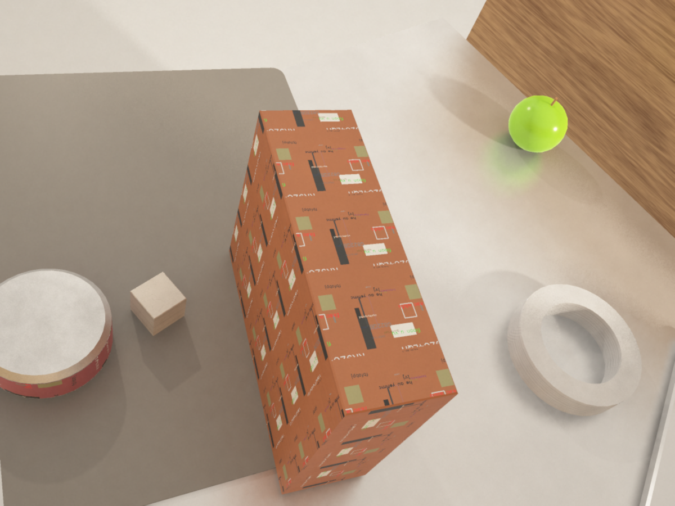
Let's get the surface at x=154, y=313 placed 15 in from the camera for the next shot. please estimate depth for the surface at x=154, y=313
Approx. 17.5 in.
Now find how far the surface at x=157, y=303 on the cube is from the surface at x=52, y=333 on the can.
Approx. 2.8 in.
